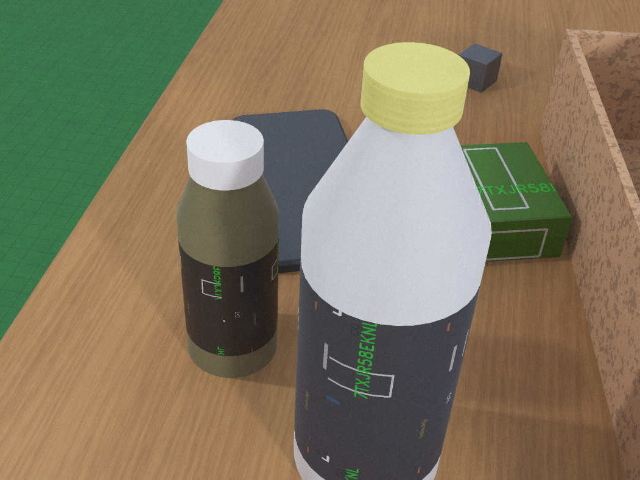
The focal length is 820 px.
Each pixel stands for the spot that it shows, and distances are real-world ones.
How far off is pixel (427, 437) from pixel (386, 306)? 7.6 cm
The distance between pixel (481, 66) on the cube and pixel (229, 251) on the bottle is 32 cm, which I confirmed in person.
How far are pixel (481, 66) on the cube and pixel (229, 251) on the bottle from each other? 32 cm
